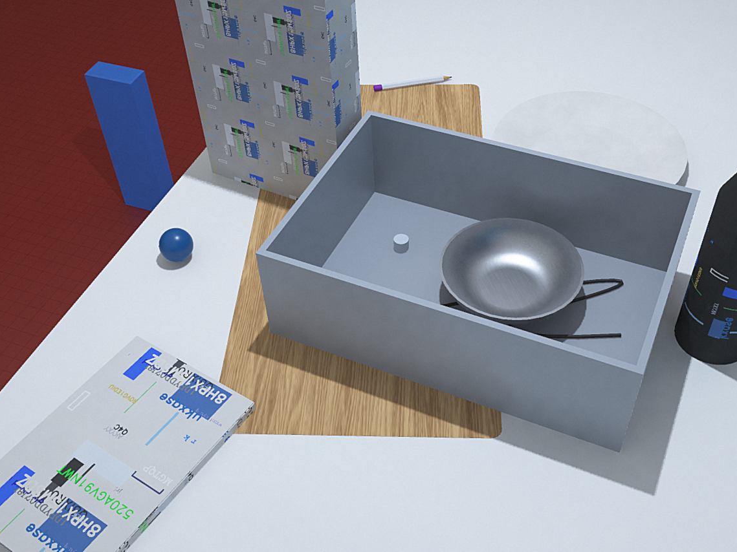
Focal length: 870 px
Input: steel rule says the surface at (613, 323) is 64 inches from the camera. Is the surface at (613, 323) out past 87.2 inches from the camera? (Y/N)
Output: N.
